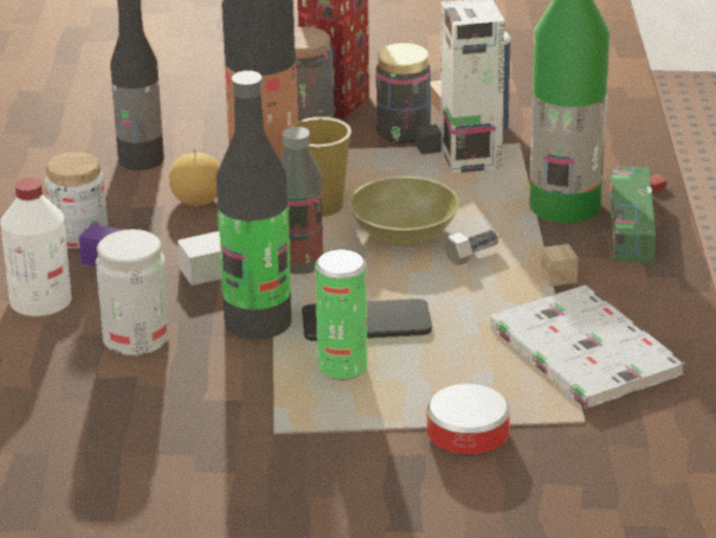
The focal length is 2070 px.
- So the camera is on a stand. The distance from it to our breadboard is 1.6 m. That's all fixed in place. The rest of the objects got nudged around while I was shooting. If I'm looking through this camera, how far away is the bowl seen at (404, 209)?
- 2.52 m
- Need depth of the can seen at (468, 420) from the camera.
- 2.09 m
